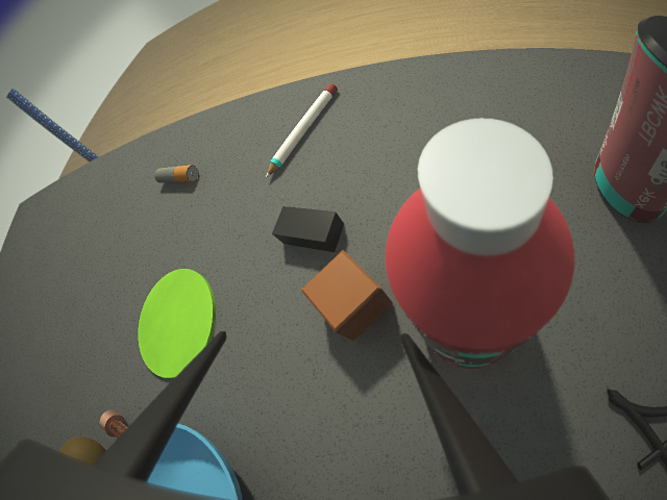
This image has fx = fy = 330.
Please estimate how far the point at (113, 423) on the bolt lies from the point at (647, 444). 40.5 centimetres
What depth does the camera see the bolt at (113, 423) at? 22.7 centimetres
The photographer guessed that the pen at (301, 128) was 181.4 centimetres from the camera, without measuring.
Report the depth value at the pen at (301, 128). 29.2 centimetres
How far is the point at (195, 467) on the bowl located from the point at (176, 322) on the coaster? 12.4 centimetres
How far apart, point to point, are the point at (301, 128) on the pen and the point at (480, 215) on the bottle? 26.1 centimetres
